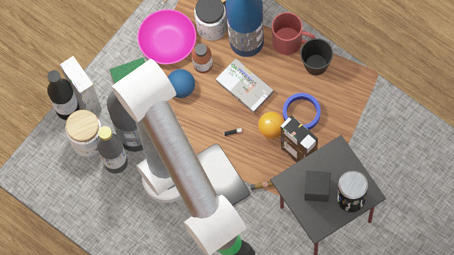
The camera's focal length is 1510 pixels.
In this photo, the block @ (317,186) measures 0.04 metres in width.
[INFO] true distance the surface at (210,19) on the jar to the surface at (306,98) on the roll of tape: 0.22 metres
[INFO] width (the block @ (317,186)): 0.04 metres
